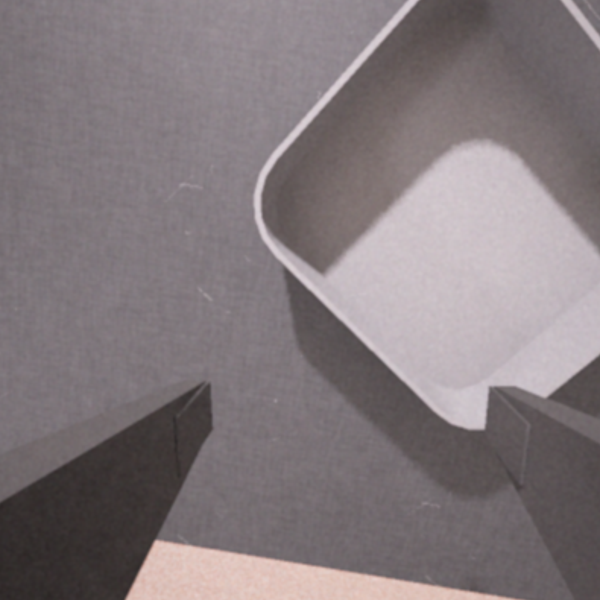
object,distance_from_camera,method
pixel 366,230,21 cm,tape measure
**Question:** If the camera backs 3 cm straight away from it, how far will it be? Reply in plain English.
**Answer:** Going by the figure you gave, it's 24 cm.

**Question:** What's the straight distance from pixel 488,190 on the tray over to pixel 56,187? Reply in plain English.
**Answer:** Straight line: 22.4 cm.

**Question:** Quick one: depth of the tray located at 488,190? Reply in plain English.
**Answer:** 19.9 cm.

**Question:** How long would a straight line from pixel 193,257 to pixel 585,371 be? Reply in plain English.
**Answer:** It comes to 22.7 cm.

